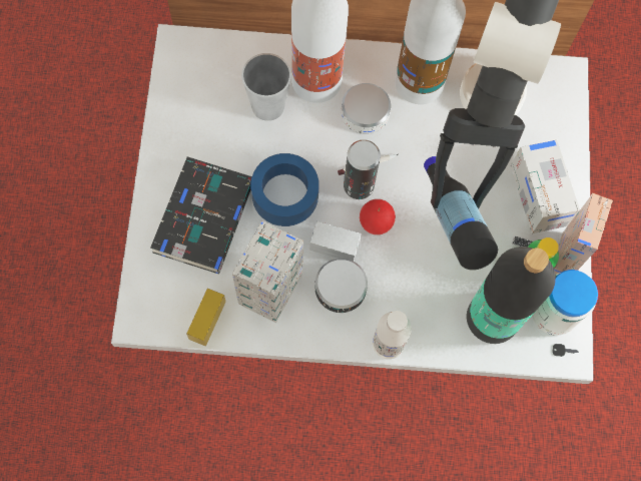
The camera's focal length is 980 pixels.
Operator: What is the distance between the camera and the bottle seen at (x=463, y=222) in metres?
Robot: 1.43 metres
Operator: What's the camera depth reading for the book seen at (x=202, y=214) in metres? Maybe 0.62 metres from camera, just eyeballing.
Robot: 1.63 metres
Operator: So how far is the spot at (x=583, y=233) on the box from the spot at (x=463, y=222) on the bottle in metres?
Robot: 0.19 metres
